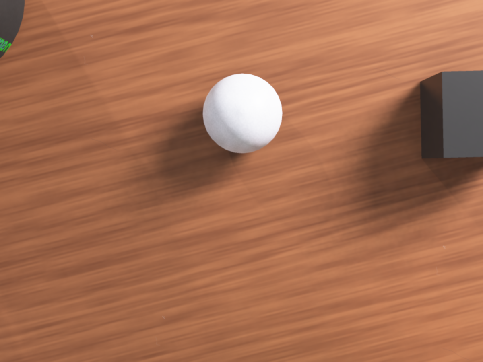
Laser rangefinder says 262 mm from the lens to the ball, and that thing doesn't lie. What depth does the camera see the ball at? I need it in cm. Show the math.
Distance from the camera = 26.2 cm (as stated)
No estimate is needed, so the answer is 26.2 cm.
